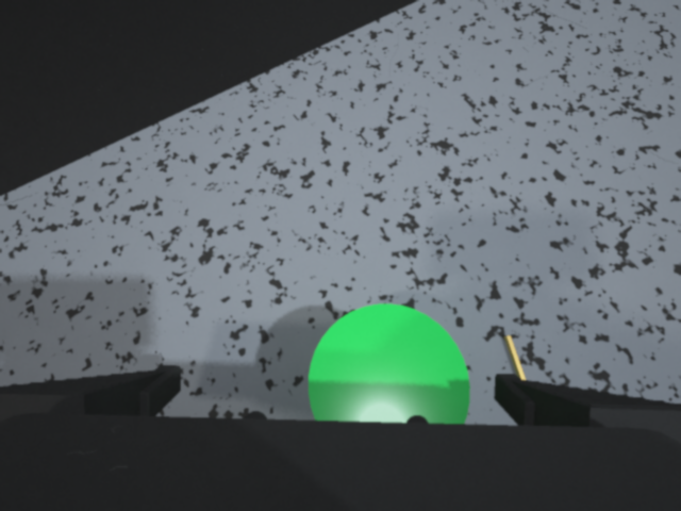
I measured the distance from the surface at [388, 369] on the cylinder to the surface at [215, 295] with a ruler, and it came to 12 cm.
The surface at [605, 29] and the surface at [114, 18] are 218.4 cm apart.
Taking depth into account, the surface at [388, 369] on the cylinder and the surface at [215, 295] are 12 cm apart.
